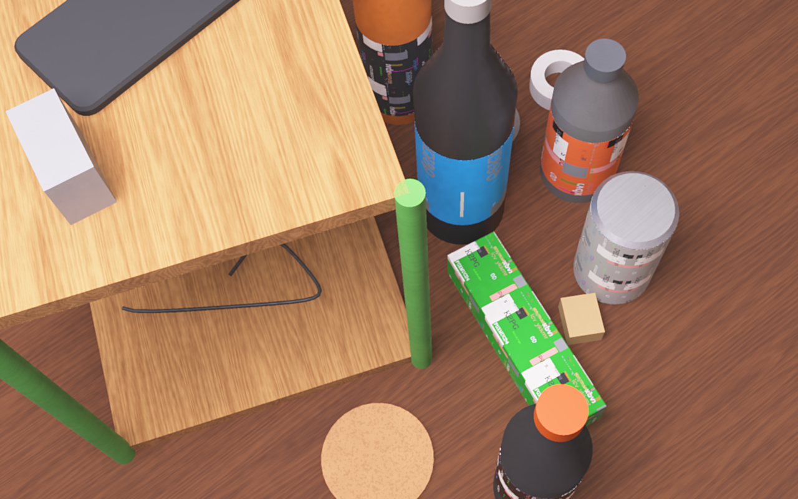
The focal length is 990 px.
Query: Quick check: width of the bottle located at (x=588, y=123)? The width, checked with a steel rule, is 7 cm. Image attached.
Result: 7 cm
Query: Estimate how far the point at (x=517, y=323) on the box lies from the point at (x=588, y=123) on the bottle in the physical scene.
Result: 18 cm
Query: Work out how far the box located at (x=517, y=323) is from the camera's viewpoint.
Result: 85.1 cm
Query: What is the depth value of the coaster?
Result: 84.7 cm
